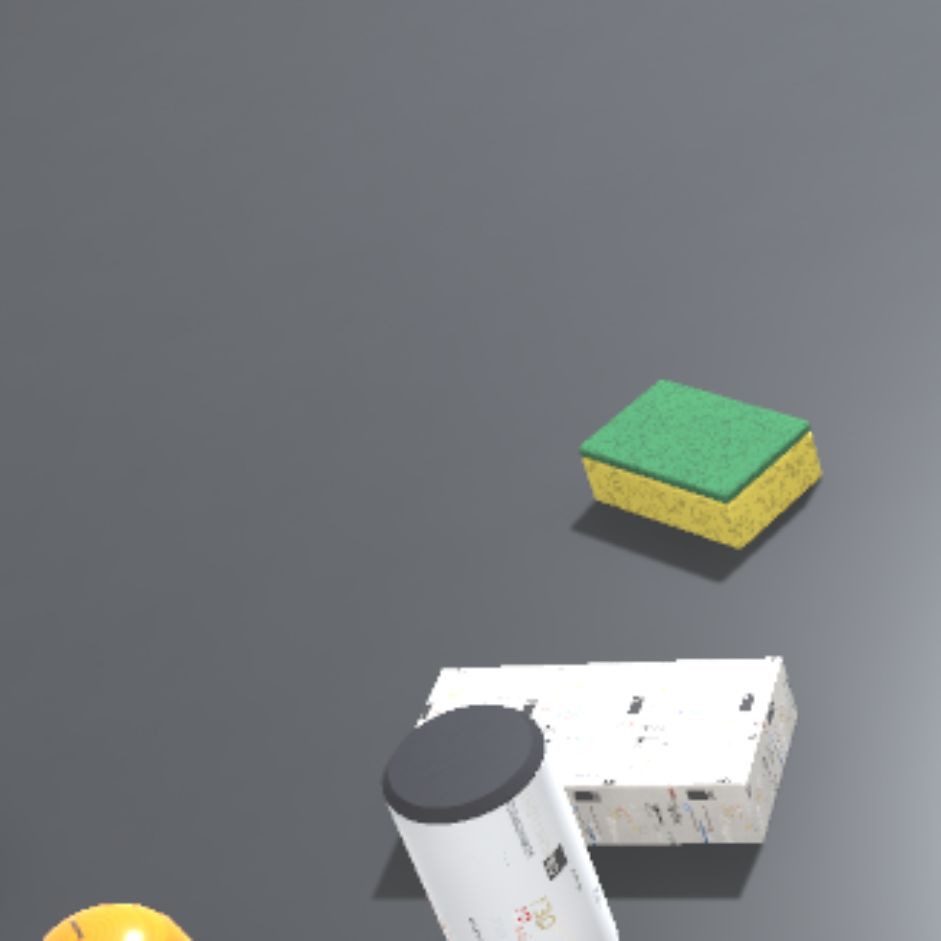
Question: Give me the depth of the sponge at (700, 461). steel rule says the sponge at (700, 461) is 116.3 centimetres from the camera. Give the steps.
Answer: Depth ≈ 116.3 cm (as stated)
Answer: 116.3 cm
